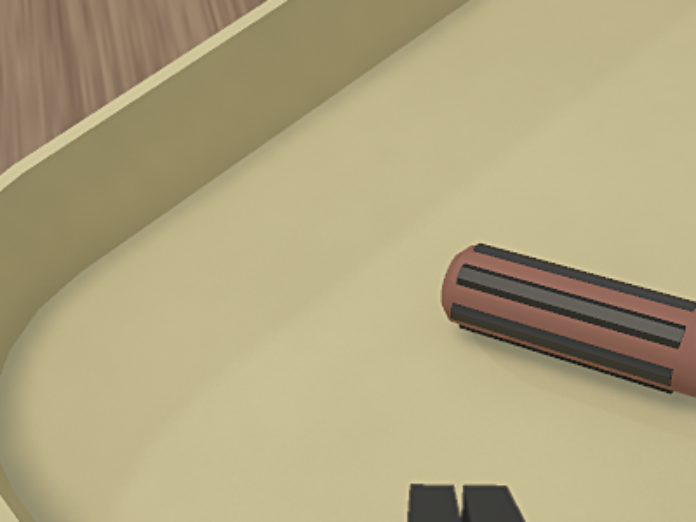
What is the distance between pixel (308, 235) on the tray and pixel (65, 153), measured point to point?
Approximately 0.08 m.
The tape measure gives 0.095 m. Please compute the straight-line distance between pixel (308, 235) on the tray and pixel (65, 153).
0.095 m.
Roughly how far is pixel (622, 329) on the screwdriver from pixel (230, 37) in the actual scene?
Approximately 0.187 m.
